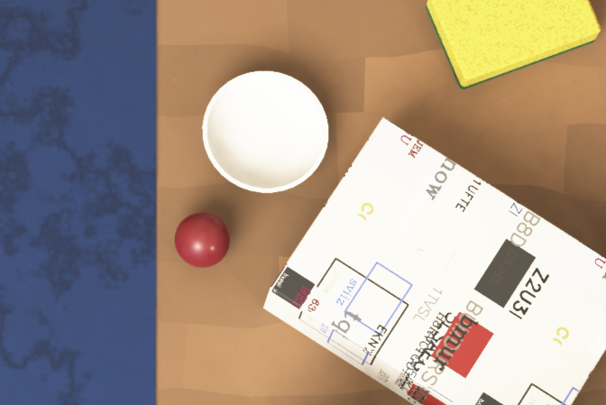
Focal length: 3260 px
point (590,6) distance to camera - 2.37 m.
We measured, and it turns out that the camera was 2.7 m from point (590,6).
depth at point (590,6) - 2.7 m.
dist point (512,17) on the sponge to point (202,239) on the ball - 0.32 m.
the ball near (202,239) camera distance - 2.61 m.
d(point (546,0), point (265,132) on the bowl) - 0.26 m.
